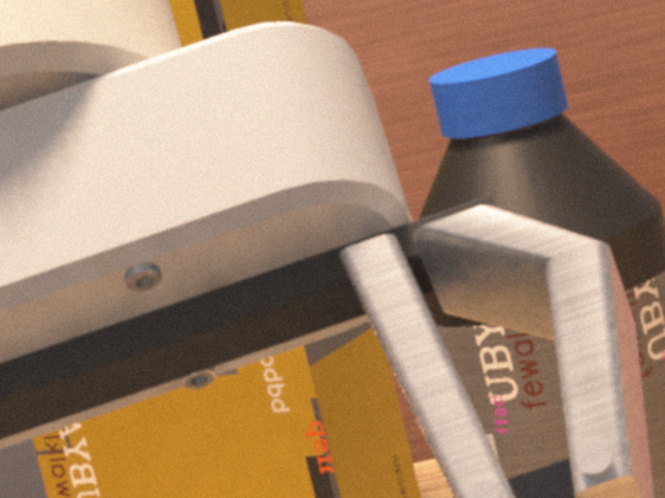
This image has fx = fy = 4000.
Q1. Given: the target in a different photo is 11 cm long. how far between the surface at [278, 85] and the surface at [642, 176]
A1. I'd say 150.5 cm.

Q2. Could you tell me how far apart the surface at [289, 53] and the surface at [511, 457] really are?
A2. They're about 37.1 cm apart.

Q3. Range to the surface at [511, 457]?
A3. The camera is 91 cm from the surface at [511, 457].

